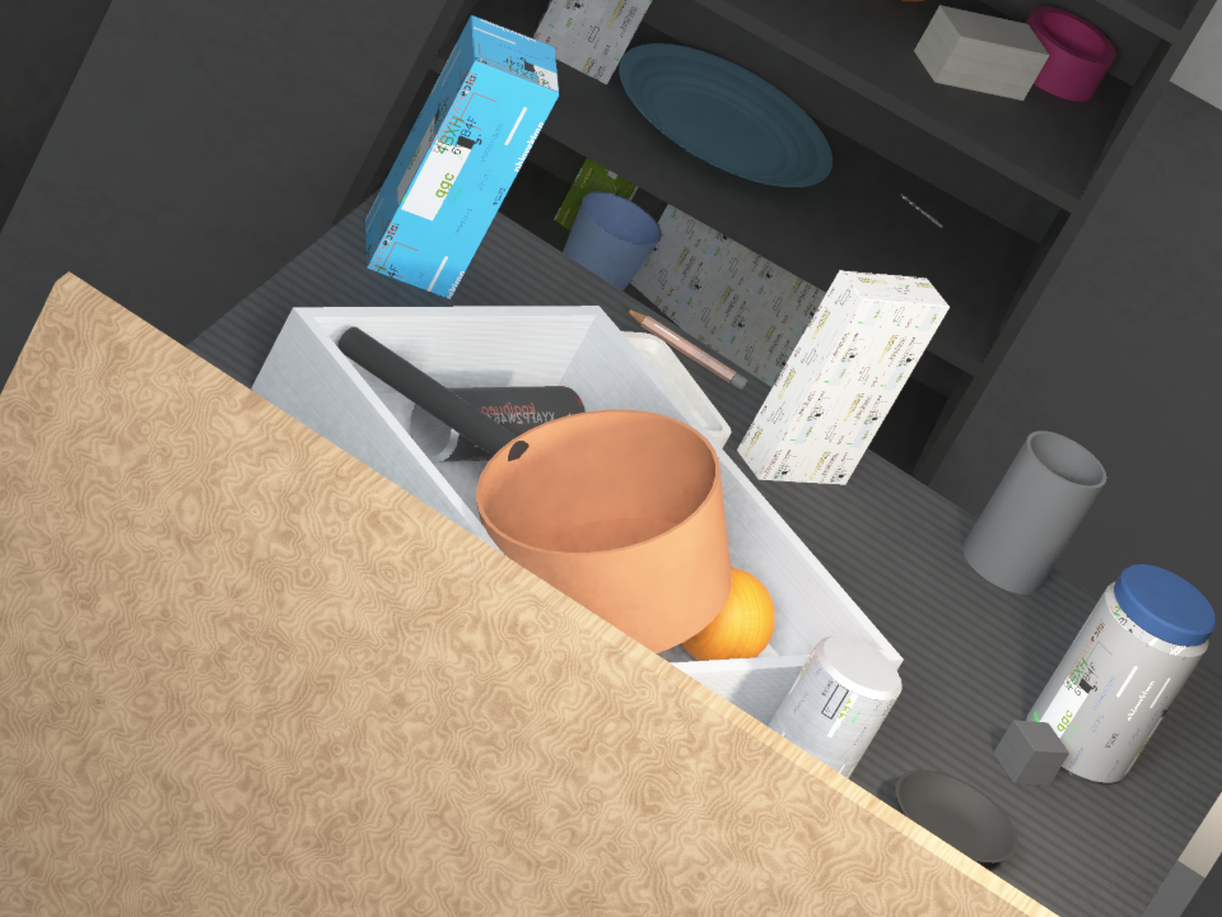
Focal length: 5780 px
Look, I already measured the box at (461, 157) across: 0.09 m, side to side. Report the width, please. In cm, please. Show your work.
Physical span = 9.0 cm (as stated)
No estimate is needed, so the answer is 9.0 cm.
